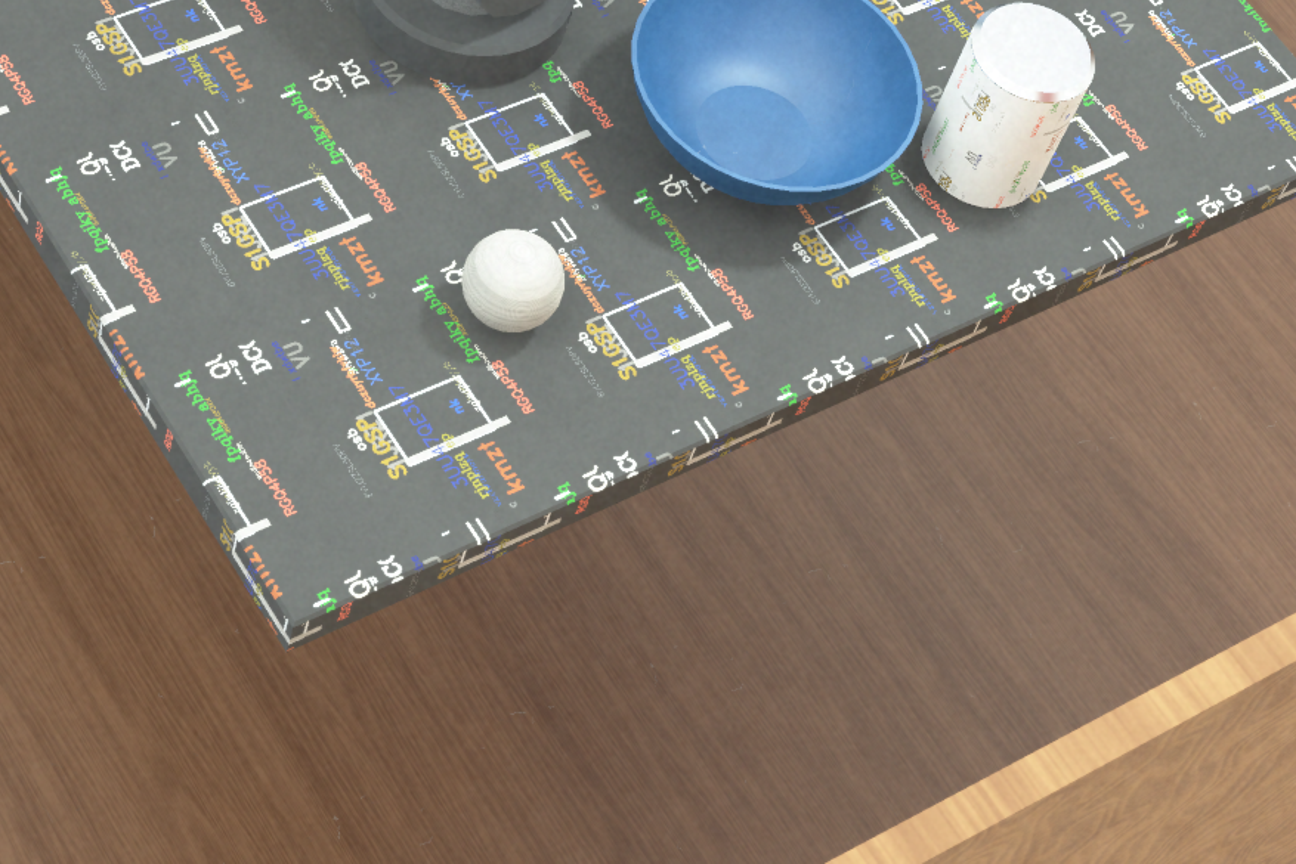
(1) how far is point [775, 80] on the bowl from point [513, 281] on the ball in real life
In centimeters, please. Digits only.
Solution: 27
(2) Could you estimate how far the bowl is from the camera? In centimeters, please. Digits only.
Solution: 191
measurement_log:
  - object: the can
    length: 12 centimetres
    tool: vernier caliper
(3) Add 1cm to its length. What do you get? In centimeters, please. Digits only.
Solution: 13
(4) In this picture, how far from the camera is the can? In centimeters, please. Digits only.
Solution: 174
